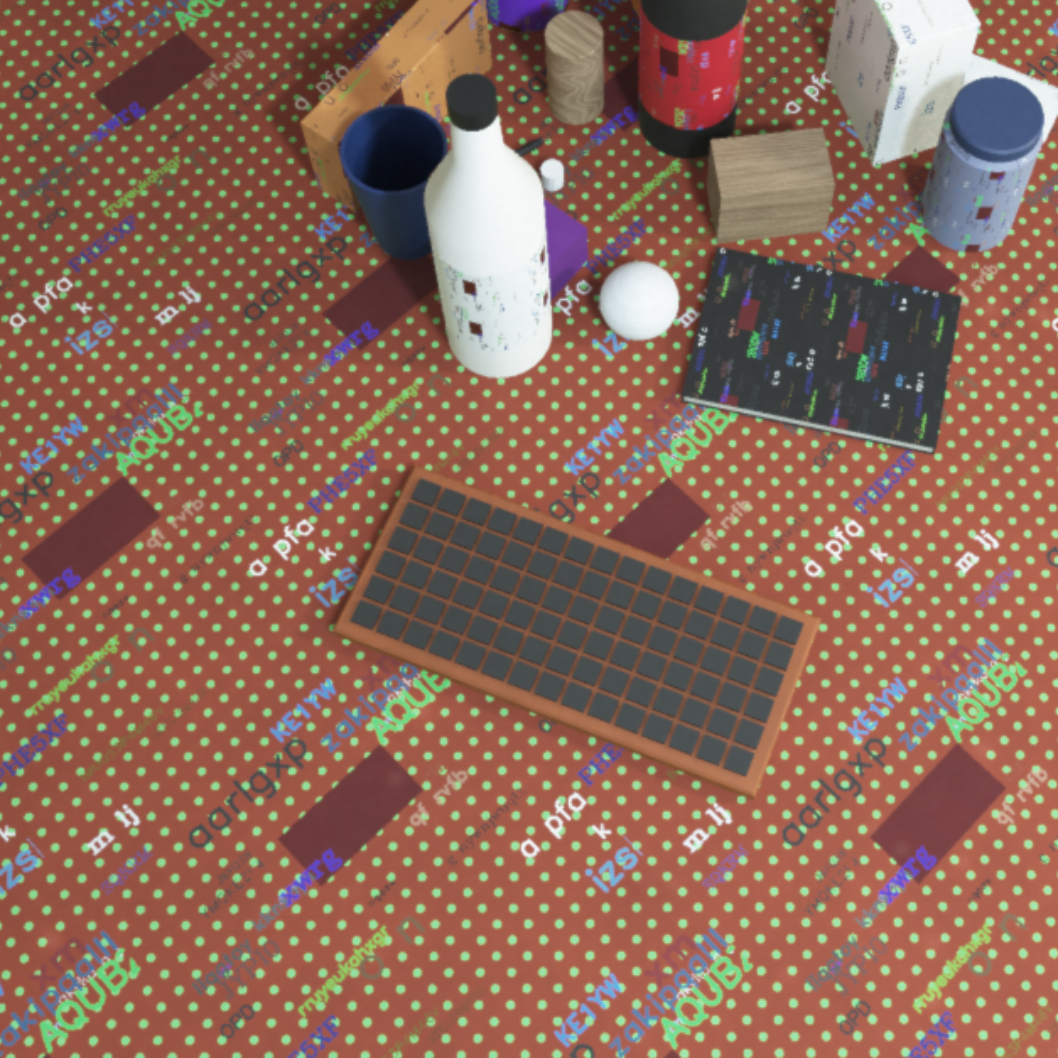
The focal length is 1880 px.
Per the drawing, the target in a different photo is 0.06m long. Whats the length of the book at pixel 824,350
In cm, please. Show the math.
Distance from the camera: about 135.5 cm
Opposite edges: (700, 324), (947, 375)
Size in the image = sqrt((947 - 700)^2 + (375 - 324)^2) = 252 px
Physical size = distance from the camera * size in the image / focal length = 135.5 * 252 / 1880 = 18.2 cm
